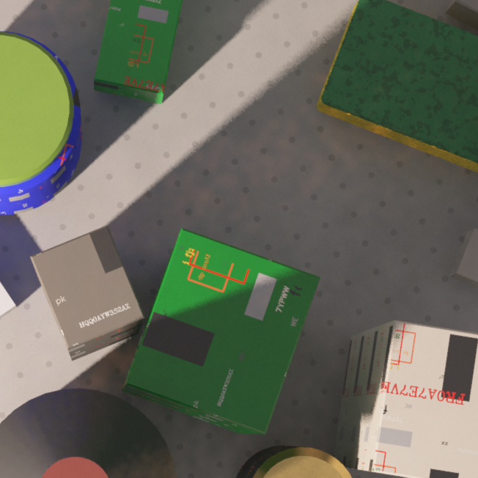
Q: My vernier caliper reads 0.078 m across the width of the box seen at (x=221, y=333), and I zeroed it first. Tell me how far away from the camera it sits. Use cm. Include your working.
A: Physical span = 7.8 cm (as stated)
Edges: (151, 309), (291, 359)
Span in pixels = √((291 − 151)² + (359 − 309)²) = 149 px
Focal length ≈ 2510 px
Depth = focal length × physical span ÷ span in pixels = 2510 × 7.8 ÷ 149 = 131.4 cm
